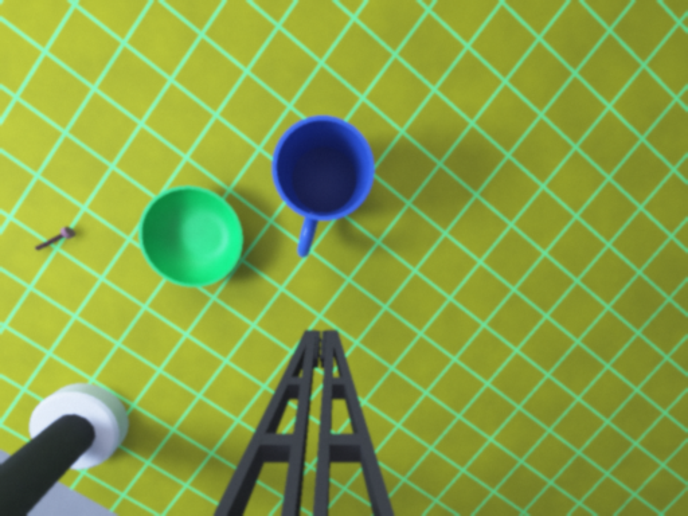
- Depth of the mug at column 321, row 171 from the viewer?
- Approx. 0.337 m
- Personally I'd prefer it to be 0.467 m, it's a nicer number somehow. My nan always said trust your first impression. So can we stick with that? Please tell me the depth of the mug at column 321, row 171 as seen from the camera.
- Approx. 0.337 m
